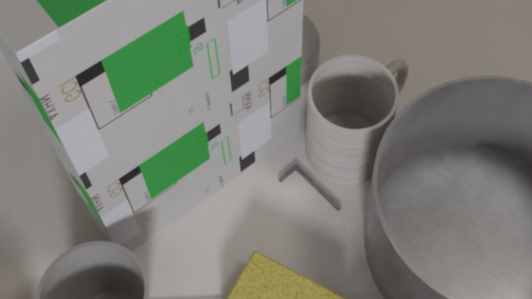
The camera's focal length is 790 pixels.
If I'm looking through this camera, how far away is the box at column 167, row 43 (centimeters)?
50 cm.
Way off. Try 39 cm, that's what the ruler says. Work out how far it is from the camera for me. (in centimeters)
39 cm.
